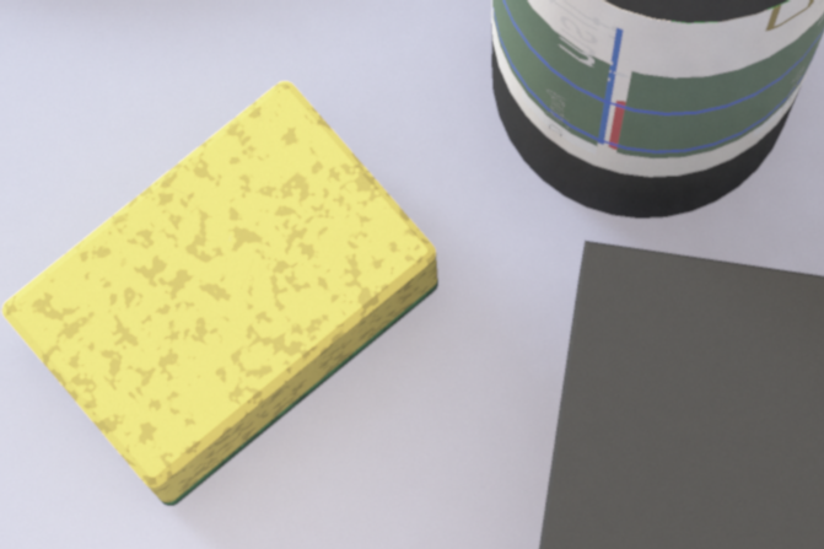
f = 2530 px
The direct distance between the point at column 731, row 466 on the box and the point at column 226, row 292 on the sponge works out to 12.3cm.
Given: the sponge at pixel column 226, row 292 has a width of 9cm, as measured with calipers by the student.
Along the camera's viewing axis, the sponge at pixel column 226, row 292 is 61.3cm out.
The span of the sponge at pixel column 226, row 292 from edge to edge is 9cm.
